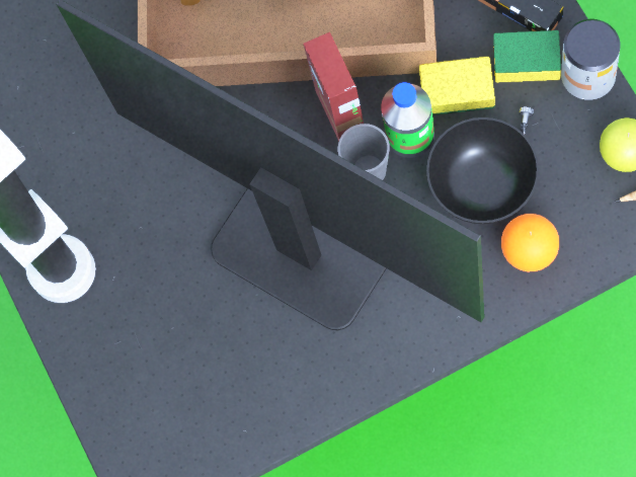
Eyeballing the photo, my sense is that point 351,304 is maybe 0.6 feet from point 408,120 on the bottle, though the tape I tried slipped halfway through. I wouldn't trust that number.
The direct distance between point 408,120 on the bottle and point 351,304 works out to 0.8 feet.
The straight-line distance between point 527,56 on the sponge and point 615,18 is 3 feet.
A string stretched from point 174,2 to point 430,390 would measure 3 feet.
